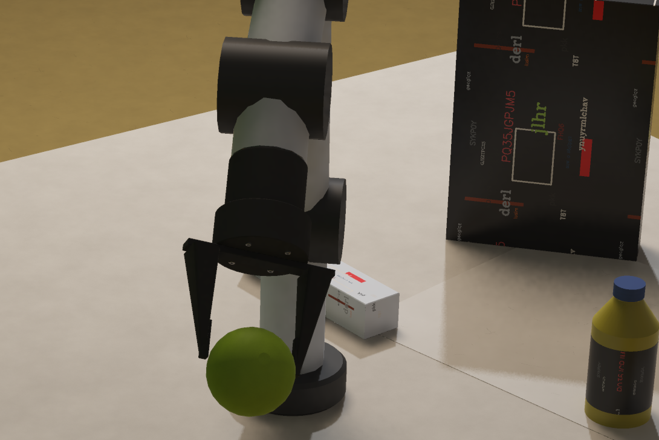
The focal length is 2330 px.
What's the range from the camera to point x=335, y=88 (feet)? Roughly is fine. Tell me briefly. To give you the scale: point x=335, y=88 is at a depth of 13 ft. Along the camera's viewing axis, point x=335, y=88 is 13 ft out.
